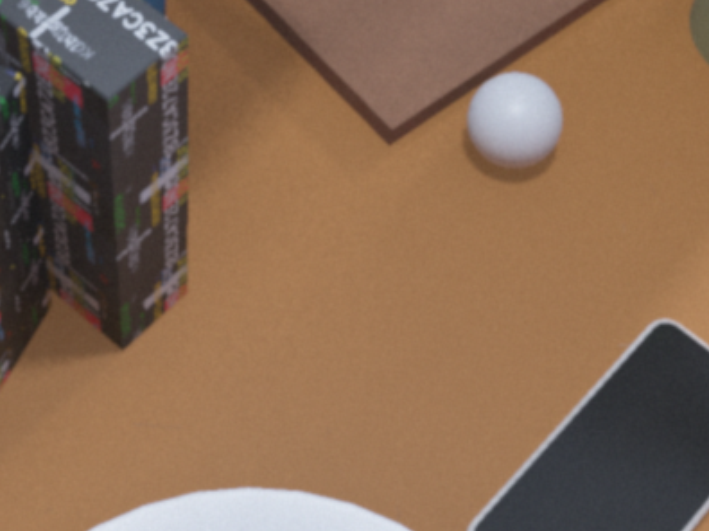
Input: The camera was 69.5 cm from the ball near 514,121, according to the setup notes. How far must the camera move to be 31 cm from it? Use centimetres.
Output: 38.5 cm
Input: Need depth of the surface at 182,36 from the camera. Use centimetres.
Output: around 54.9 cm
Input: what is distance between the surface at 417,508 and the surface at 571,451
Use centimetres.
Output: around 5.9 cm
